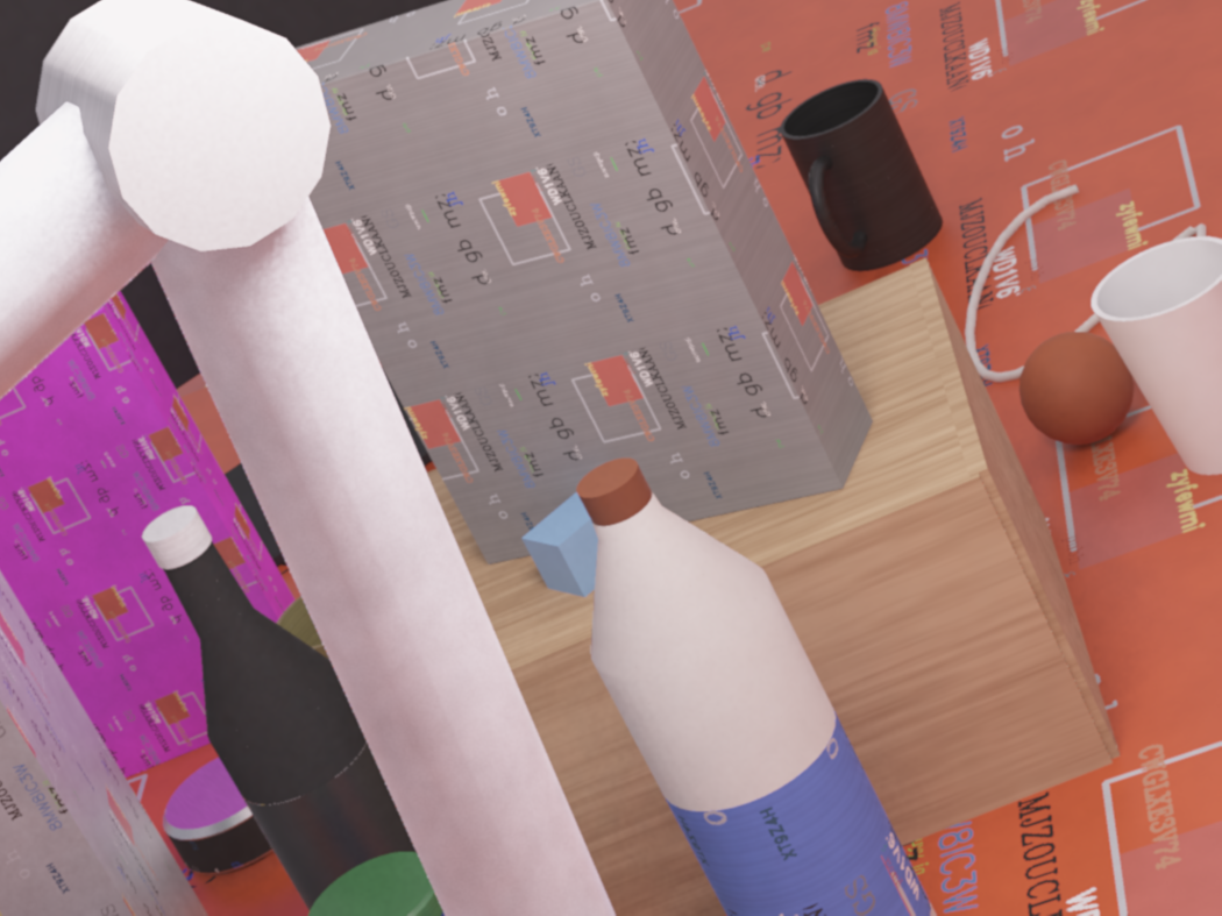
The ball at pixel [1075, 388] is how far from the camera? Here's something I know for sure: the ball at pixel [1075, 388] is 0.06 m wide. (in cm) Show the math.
Actual span ≈ 6.0 cm (as stated)
Endpoints: (1025, 413), (1124, 364)
Span in the image = sqrt((1124 - 1025)^2 + (413 - 364)^2) = 110 px
Focal length ≈ 3640 px
Depth = focal length * actual span / span in the image = 3640 * 6.0 / 110 = 198.5 cm
